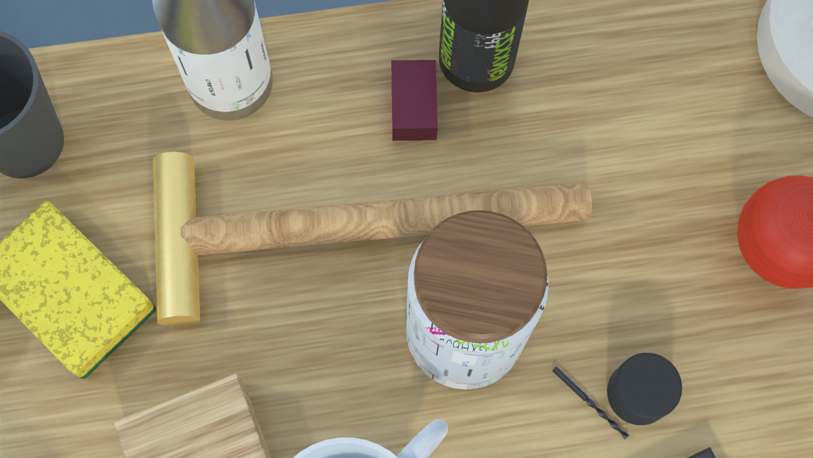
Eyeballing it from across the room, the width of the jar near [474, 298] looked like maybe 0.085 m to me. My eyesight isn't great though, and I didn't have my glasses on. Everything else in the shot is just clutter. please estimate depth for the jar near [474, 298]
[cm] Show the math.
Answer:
True size ~ 7.4 cm
Opposite edges: (410, 266), (532, 331)
Size in pixels = sqrt((532 - 410)**2 + (331 - 266)**2) = 138 px
Focal length ~ 1080 px
Depth = focal length * true size / size in pixels = 1080 * 7.4 / 138 = 57.9 cm
